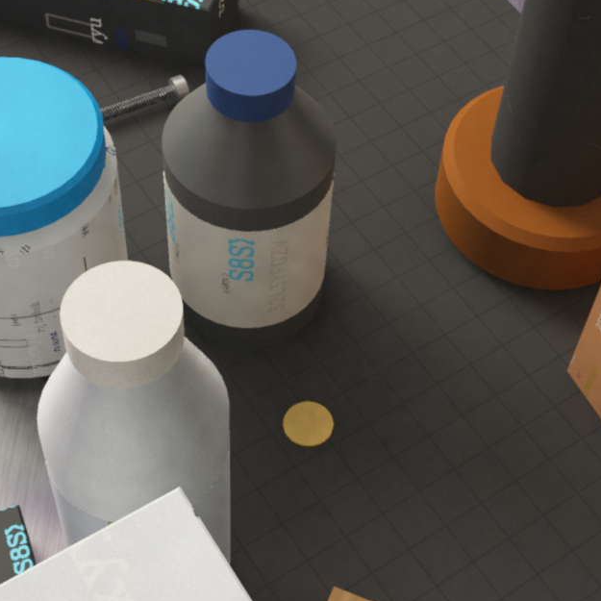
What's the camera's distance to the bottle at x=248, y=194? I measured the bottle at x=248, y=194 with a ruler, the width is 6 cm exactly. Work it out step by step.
Actual span ≈ 6.0 cm (given)
Endpoints: (164, 188), (332, 188)
Span in pixels = 332 - 164 = 168 px
Focal length ≈ 1310 px
Distance from the camera = focal length * actual span / span in pixels = 1310 * 6.0 / 168 = 46.8 cm
